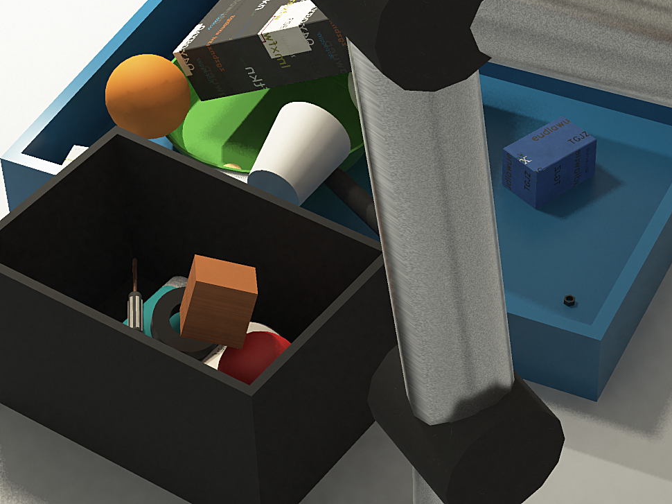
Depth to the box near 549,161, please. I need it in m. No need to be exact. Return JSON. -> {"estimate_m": 2.1}
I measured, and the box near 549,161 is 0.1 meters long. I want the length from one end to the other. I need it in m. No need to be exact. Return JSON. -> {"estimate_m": 0.1}
